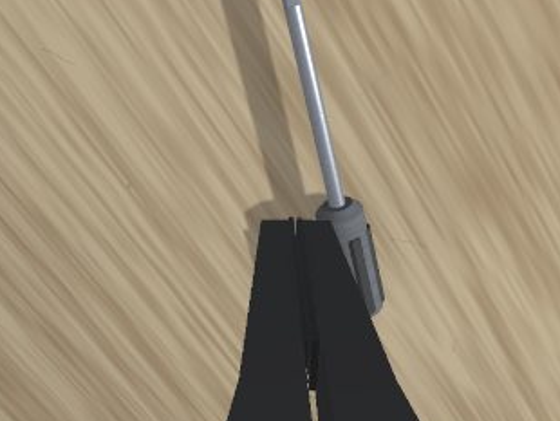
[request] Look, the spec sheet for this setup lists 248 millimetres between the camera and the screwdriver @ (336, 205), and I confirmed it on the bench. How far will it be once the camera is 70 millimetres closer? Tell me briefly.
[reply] That would be 178 millimetres.
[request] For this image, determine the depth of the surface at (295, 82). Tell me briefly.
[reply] Seen from the camera, the surface at (295, 82) lies at a depth of 237 millimetres.
